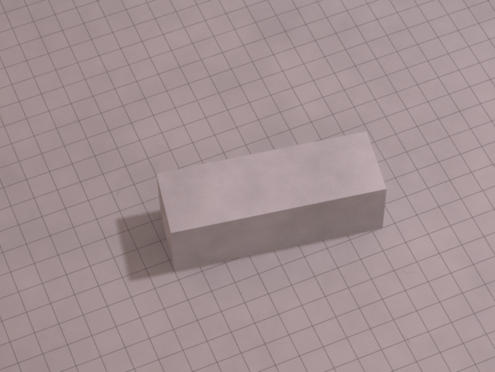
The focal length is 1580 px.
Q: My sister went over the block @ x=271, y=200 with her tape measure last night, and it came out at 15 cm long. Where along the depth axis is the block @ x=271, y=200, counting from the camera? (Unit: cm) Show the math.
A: Physical span ≈ 15.0 cm (as stated)
Opposite edges: (163, 222), (382, 177)
Apparent span = √((382 - 163)² + (222 - 177)²) = 224 px
Depth = focal length × physical span / apparent span = 1580 × 15.0 / 224 = 105.8 cm
